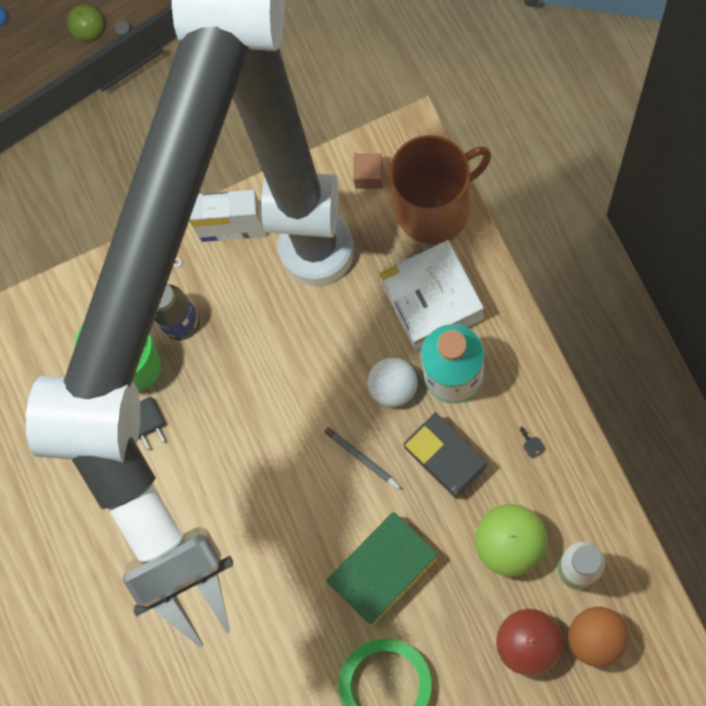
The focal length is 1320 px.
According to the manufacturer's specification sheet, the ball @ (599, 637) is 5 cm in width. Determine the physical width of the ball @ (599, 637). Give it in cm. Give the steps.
Actual size = 5.0 cm (as stated)
Answer: 5.0 cm
